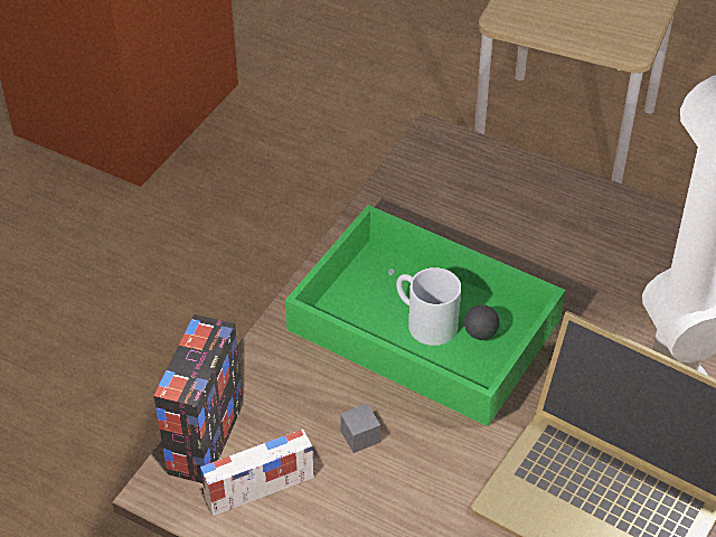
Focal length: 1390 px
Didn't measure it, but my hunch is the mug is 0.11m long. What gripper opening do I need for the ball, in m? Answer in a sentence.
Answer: I'd put it at 0.06m.
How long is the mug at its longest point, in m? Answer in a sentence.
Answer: My estimate is 0.12m.
